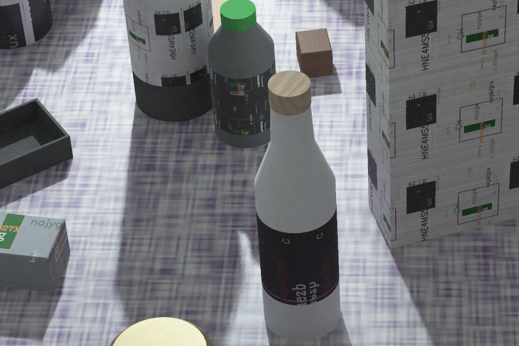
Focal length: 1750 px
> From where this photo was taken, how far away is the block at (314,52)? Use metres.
The block at (314,52) sits about 1.58 m away.
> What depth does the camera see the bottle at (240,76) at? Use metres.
The depth is 1.48 m.
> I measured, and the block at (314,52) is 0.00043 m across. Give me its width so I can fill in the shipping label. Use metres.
Roughly 0.03 m. The 0.00043 m figure must have the wrong number or unit.
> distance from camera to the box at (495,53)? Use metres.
The box at (495,53) sits about 1.33 m away.
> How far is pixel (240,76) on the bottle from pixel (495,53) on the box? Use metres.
About 0.25 m, straight-line.
